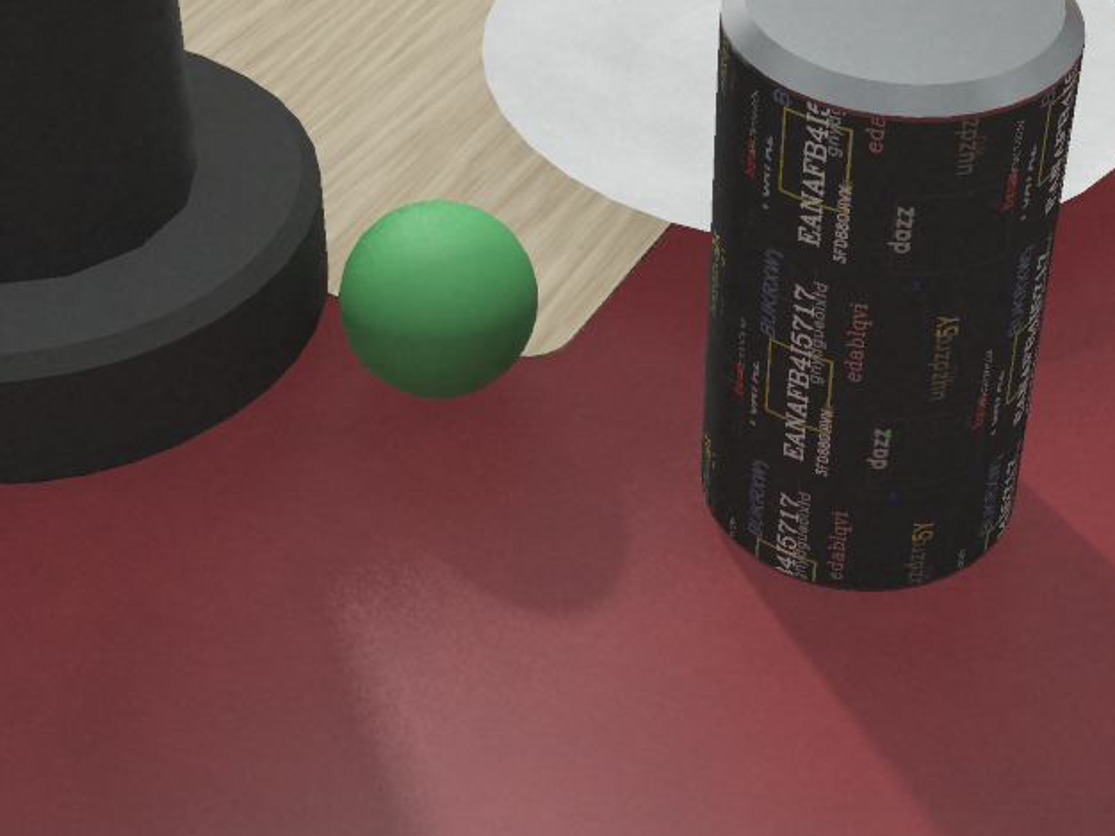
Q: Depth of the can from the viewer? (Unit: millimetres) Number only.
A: 427
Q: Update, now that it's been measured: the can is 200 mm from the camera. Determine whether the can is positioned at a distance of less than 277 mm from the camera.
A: yep
